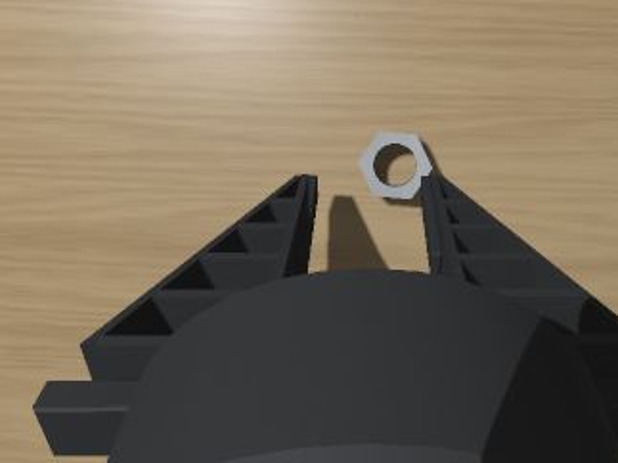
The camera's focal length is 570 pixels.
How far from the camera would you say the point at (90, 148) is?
approximately 194 millimetres

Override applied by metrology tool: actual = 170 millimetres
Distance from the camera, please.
170 millimetres

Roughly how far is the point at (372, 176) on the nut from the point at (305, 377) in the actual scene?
approximately 95 millimetres

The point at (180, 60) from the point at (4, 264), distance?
approximately 77 millimetres

